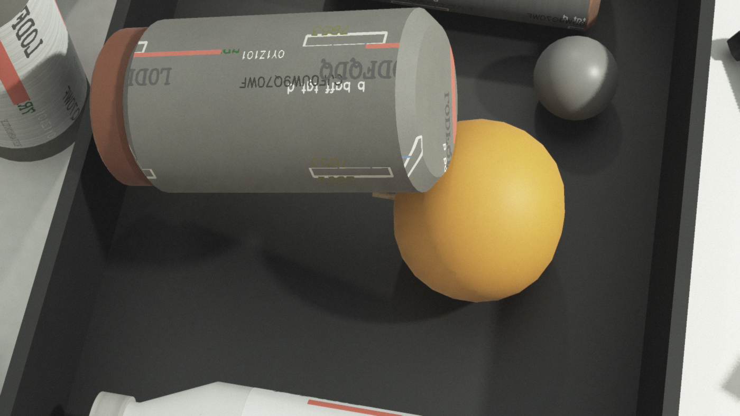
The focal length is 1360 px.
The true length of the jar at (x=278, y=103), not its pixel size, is 149 mm.
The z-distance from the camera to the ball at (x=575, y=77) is 622 mm.
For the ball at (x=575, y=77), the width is 39 mm.
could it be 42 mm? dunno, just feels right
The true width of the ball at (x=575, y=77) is 39 mm.
